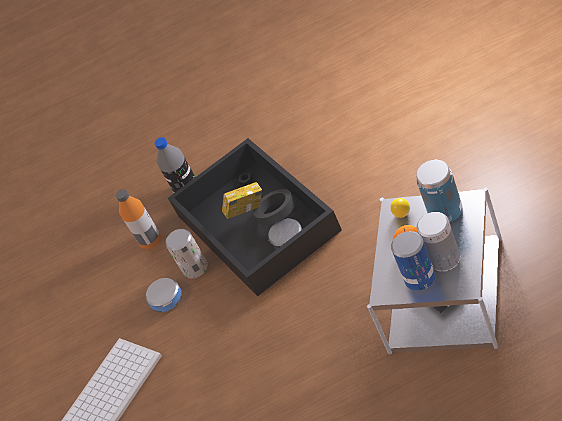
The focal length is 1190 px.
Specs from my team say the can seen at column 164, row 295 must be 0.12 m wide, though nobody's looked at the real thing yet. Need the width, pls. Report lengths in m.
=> The can seen at column 164, row 295: about 0.09 m.
